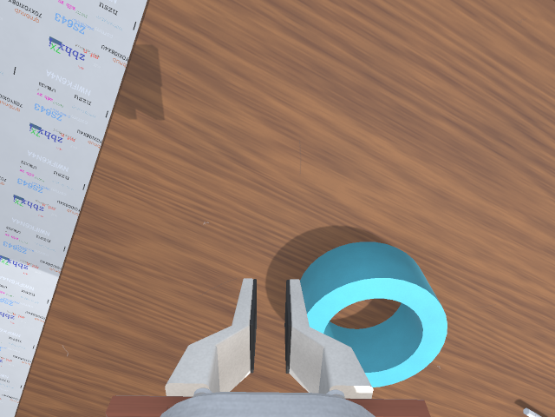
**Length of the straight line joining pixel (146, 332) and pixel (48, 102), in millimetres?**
about 808 mm

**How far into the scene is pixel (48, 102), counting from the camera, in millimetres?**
about 922 mm

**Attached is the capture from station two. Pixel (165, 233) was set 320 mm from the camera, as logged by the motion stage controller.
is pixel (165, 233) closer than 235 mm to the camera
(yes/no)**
no

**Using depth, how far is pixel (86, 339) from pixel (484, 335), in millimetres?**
about 392 mm

